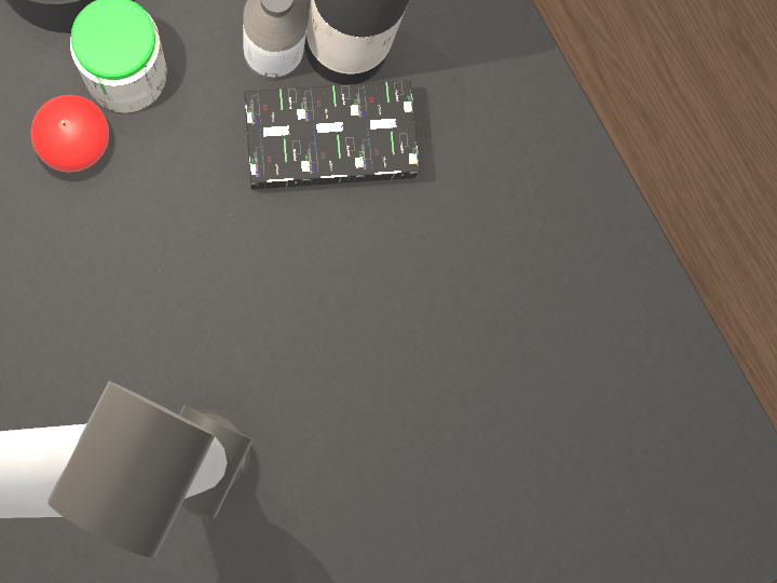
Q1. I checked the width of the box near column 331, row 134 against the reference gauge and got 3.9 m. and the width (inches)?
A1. It looks closer to 3.9 inches, so I'd double-check that 3.9 m.

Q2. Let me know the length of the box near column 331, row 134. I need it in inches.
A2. ~6.6 inches

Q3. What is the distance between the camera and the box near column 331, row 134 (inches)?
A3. ~45.1 inches

